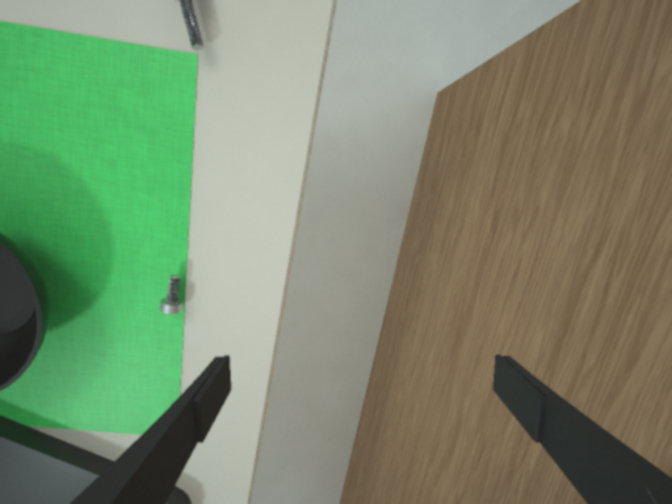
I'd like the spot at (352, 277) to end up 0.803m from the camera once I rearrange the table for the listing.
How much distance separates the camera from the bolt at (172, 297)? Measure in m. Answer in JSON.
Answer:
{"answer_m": 0.256}
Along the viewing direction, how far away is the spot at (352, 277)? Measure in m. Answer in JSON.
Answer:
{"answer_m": 1.083}
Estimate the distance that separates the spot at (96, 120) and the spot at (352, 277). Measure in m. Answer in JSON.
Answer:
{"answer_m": 0.889}
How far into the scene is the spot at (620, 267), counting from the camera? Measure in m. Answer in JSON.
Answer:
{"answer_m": 0.326}
